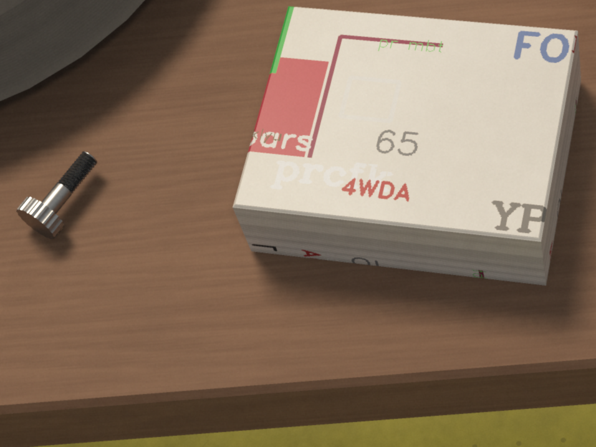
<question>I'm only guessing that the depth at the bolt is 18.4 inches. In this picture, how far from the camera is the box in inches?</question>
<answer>19.3 inches</answer>
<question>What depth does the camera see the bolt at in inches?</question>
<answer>20.5 inches</answer>
